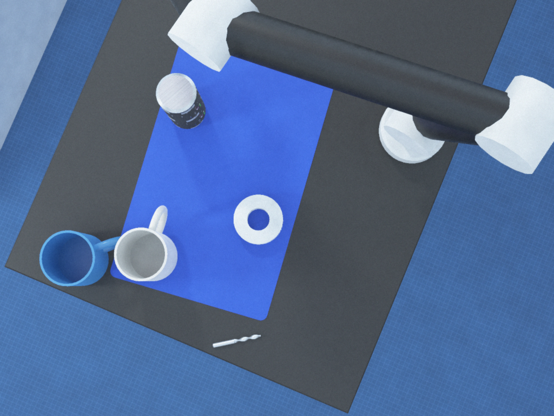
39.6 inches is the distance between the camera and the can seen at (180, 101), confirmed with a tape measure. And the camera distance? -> 39.6 inches.
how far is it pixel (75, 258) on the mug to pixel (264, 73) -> 12.6 inches.
